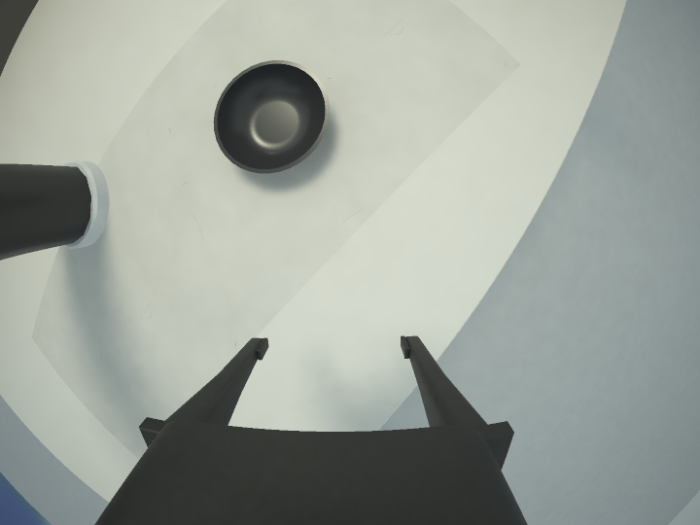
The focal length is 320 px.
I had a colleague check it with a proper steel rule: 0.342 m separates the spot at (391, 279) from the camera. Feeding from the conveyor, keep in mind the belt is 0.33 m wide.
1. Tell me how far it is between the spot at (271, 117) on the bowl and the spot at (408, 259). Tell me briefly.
Straight line: 0.211 m.
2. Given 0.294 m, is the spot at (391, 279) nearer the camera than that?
nope
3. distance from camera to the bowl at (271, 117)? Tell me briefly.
It's 0.309 m away.
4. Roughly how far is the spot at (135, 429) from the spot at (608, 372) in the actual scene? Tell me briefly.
I get 1.996 m.
